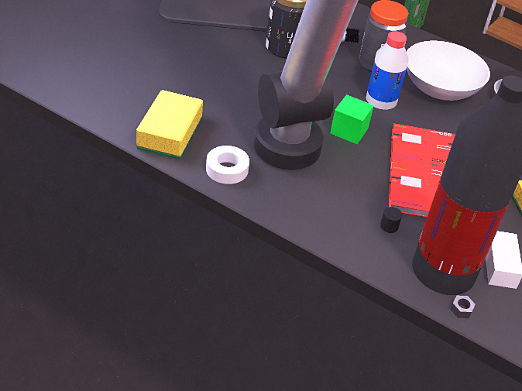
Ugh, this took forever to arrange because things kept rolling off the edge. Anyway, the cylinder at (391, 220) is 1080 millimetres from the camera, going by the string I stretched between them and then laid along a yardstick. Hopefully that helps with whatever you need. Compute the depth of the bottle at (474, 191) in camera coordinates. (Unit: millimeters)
907 millimetres

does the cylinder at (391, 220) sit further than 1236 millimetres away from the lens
No

